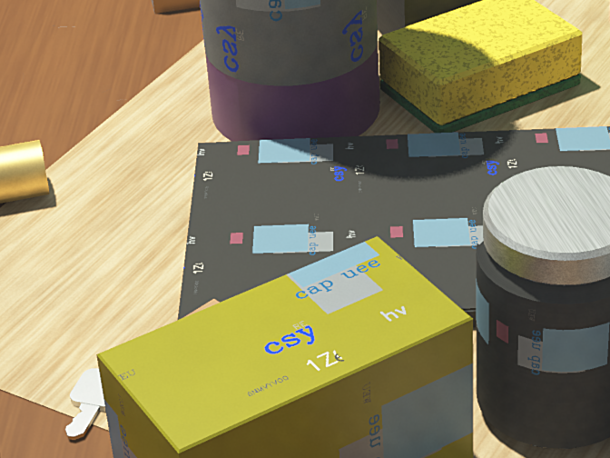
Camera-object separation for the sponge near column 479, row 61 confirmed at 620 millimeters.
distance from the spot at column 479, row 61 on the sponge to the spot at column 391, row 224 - 84 millimeters
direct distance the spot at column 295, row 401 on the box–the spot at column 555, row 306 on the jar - 76 millimeters
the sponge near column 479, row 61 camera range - 620 millimeters
